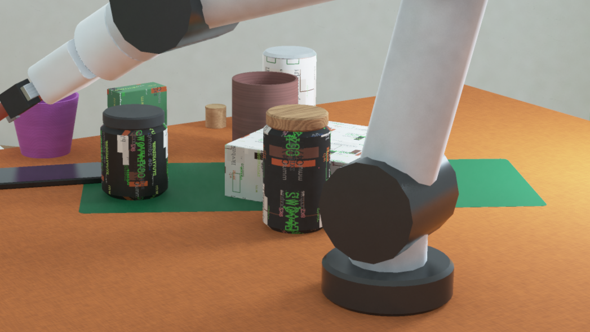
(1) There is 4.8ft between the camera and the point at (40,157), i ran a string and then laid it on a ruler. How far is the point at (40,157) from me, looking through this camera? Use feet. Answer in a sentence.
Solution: That's given as 4.8ft.
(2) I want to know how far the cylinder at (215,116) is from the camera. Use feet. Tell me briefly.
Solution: 5.2ft.
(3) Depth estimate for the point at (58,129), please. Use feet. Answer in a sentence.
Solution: The depth is 4.8ft.
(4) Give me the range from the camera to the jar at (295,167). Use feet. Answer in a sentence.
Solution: The depth is 4ft.
